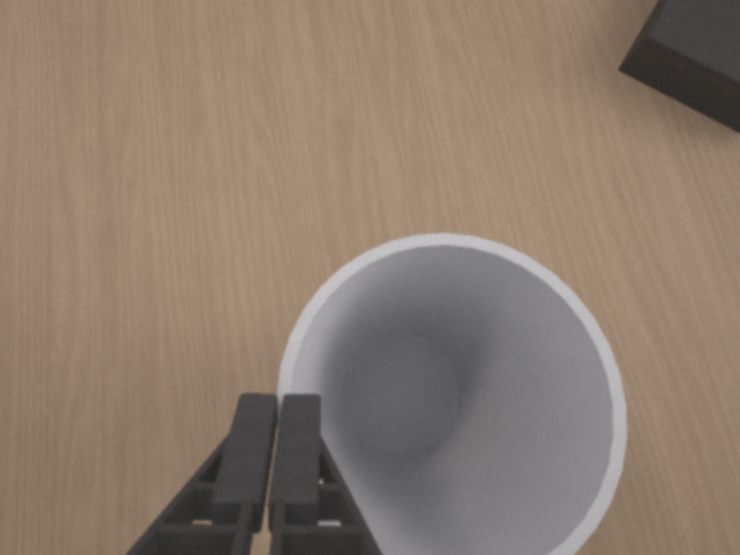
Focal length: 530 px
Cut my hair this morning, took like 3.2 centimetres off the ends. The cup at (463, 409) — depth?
~22.5 centimetres.
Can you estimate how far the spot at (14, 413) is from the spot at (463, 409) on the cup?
~19.4 centimetres.
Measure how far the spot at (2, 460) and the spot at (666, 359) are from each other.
~29.2 centimetres.
